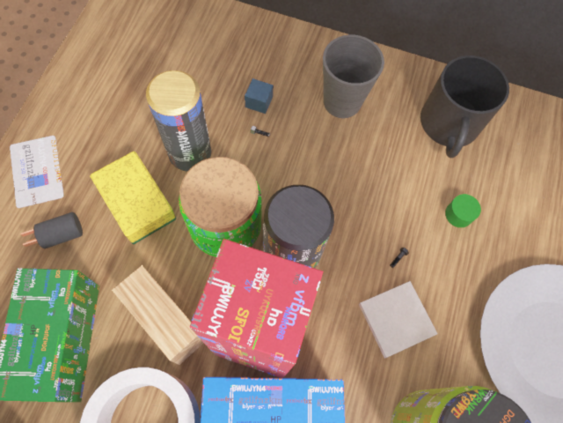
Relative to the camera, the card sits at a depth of 59.6 cm.
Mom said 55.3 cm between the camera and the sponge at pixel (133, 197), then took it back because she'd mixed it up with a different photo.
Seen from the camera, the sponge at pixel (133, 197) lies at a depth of 55.5 cm.
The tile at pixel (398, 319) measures 6.3 cm across.
